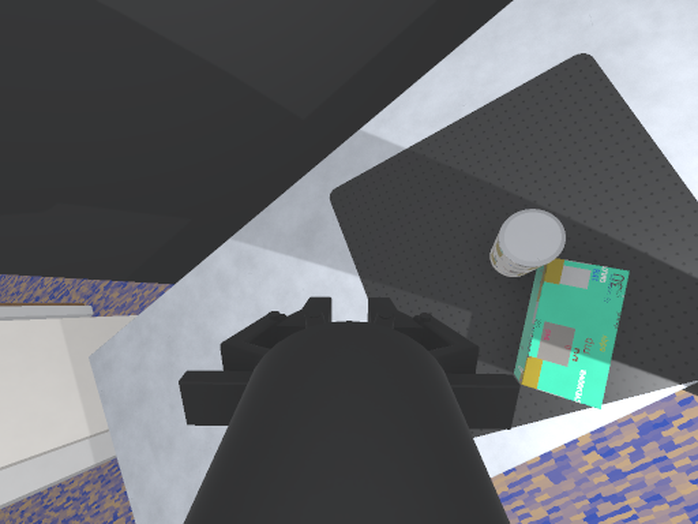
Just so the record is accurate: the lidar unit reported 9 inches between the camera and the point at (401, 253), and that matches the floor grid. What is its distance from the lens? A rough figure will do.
9 inches, going by the figure you gave.
